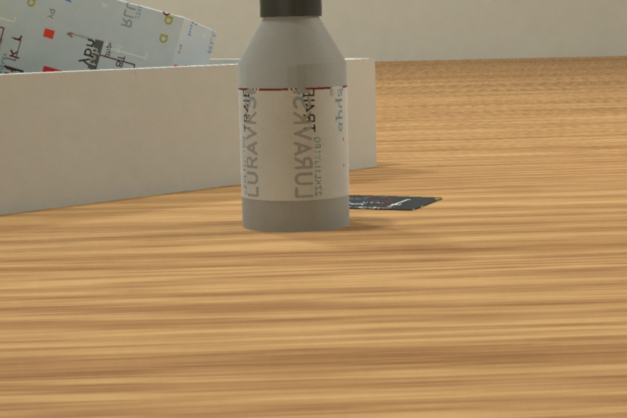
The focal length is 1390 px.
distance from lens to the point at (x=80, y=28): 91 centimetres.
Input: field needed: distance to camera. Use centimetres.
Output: 91 centimetres.
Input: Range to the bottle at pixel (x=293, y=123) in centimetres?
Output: Approximately 66.1 centimetres.
